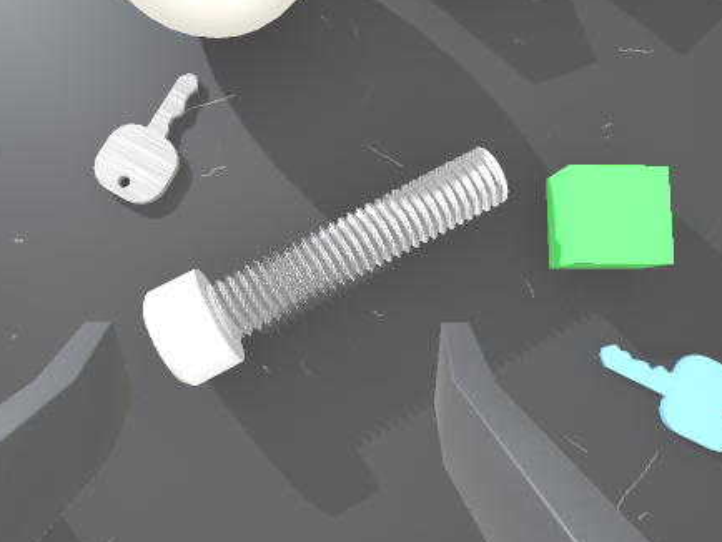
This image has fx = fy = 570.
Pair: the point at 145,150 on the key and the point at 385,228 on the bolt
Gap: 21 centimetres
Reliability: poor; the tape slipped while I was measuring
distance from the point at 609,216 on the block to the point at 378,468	10.9 centimetres
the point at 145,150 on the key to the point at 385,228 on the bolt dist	8.4 centimetres
